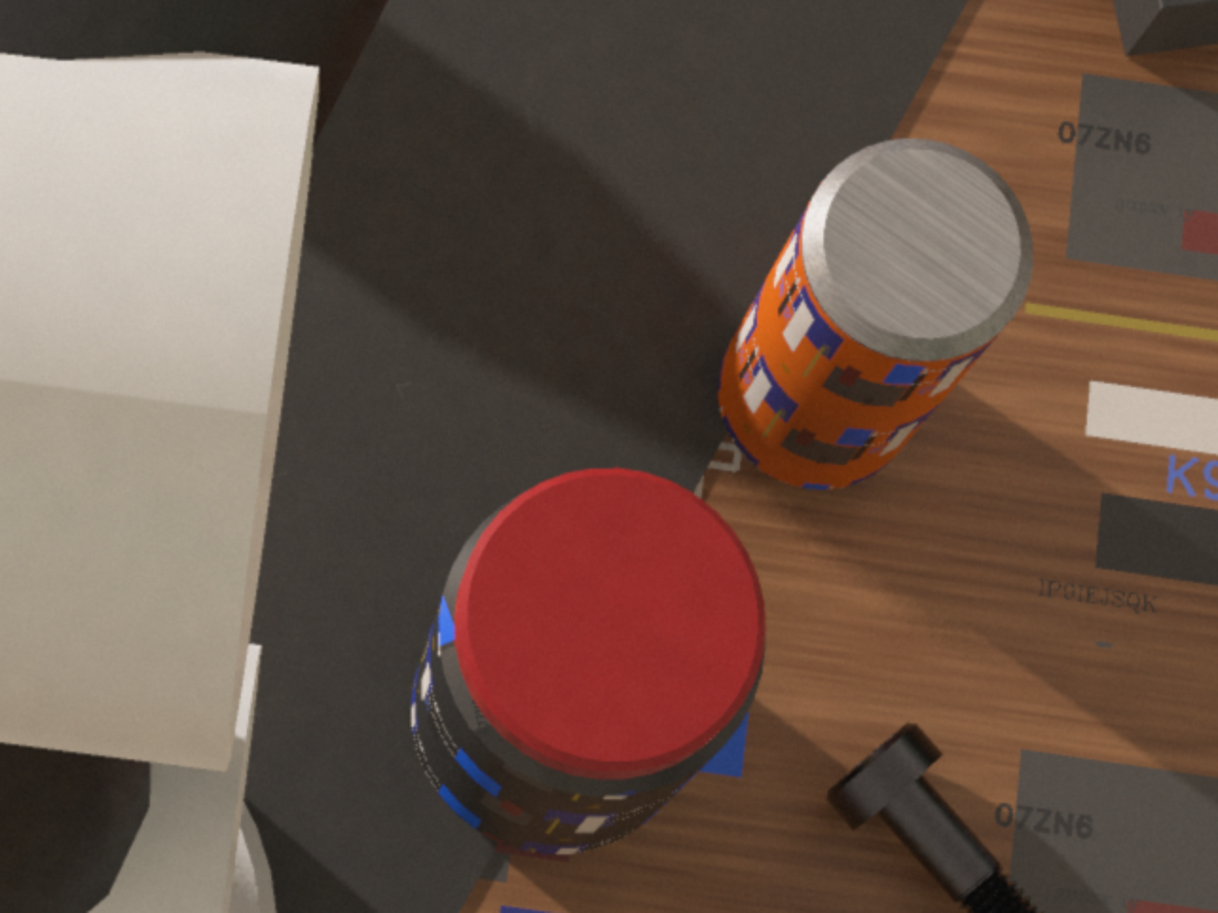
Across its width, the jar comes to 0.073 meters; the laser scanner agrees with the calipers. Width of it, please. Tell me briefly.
0.073 meters wide.
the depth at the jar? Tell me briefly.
0.689 meters from the camera.
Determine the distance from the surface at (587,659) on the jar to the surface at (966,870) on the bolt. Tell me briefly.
0.16 meters
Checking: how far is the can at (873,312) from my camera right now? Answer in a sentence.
That's 0.709 meters.
